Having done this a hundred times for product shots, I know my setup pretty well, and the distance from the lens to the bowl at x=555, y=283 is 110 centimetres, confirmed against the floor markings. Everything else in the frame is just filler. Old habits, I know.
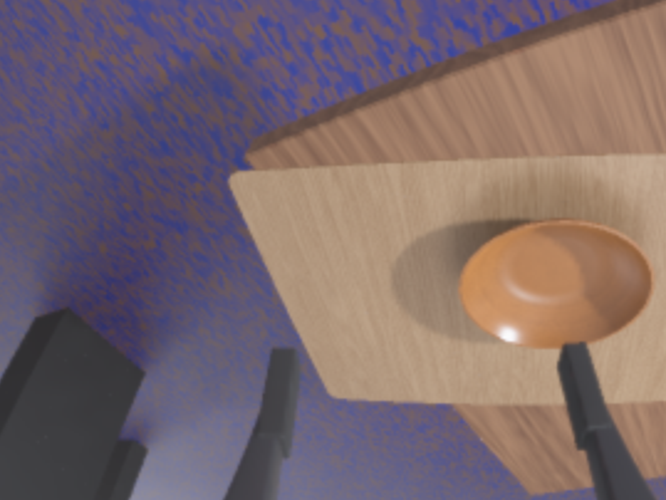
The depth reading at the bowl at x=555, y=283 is 110 centimetres.
